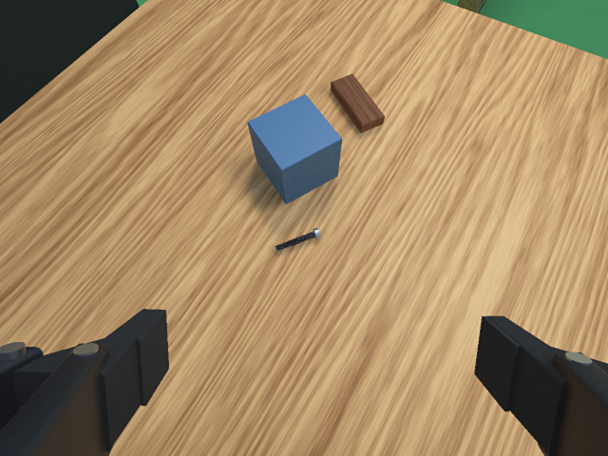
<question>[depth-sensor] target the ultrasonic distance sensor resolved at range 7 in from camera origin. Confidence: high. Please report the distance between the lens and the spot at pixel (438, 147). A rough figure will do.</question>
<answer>The spot at pixel (438, 147) sits about 11 in away.</answer>
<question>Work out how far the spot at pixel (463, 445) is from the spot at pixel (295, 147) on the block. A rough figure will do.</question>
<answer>Roughly 8 in.</answer>
